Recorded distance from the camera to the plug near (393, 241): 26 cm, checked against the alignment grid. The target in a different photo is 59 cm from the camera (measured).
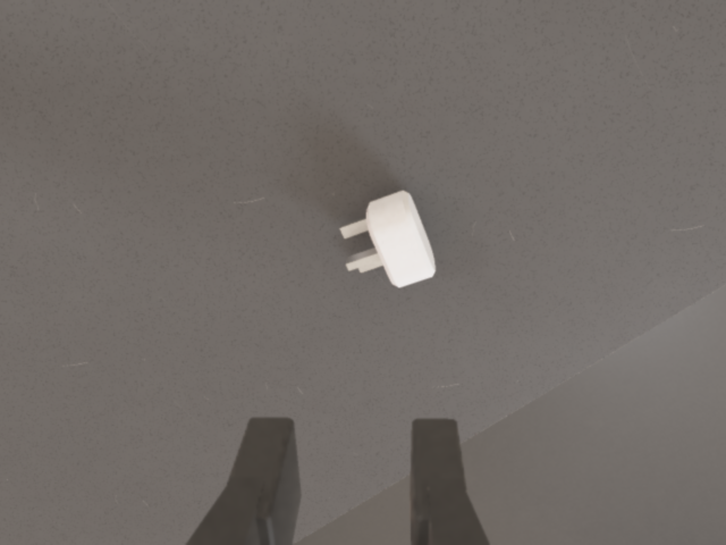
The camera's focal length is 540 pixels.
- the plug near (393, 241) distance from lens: 26 cm
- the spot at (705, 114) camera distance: 25 cm
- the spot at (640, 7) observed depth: 23 cm
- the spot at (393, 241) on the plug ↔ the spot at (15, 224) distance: 21 cm
